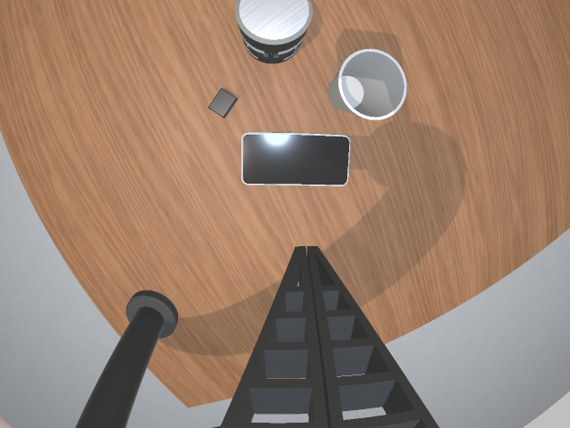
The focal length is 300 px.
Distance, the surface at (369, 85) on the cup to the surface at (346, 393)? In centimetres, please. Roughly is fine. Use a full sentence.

A string stretched from the surface at (369, 85) on the cup to the surface at (346, 393) would measure 36 cm.

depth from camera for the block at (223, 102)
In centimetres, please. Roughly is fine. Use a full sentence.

The distance from the camera to the block at (223, 102) is 35 cm.

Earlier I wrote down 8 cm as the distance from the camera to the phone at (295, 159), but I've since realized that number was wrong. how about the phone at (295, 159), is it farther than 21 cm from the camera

Yes.

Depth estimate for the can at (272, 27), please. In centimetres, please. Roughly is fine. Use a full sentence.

The z-distance from the camera to the can at (272, 27) is 24 cm.

